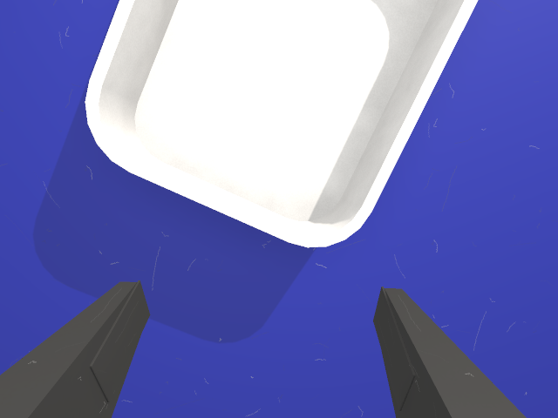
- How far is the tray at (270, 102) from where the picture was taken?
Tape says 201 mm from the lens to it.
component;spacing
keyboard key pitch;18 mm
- 201 mm
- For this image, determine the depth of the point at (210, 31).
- about 193 mm
